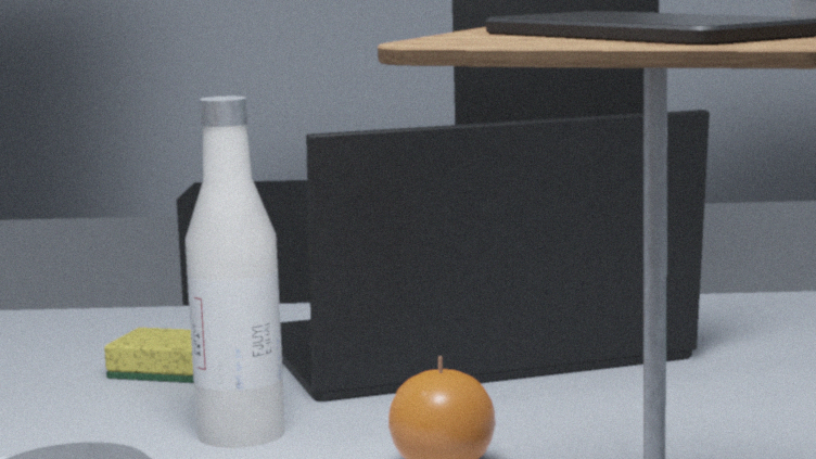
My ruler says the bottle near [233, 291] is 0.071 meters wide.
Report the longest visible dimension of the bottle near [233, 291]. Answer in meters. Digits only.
0.283
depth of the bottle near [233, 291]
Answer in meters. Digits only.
1.215
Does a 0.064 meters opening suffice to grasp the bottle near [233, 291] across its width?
no
